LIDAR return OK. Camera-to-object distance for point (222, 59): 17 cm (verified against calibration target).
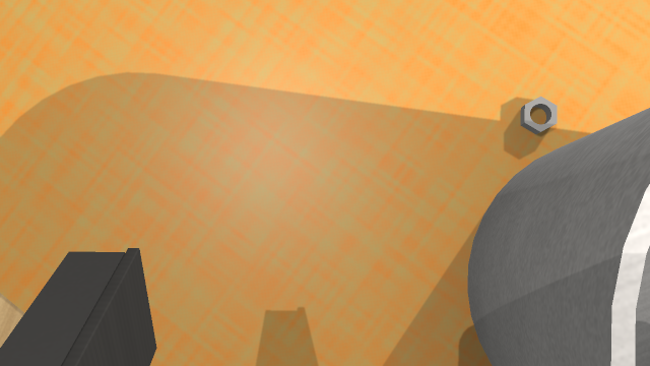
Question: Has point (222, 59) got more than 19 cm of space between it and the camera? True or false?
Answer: False.

